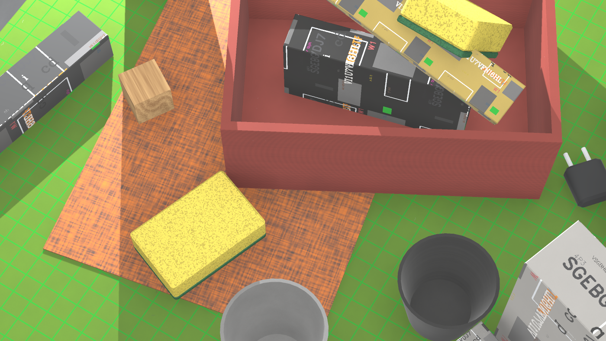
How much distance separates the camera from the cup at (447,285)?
1155 mm.
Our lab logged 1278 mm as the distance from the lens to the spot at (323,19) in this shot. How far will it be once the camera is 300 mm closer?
978 mm.
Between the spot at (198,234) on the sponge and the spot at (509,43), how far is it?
381 mm.
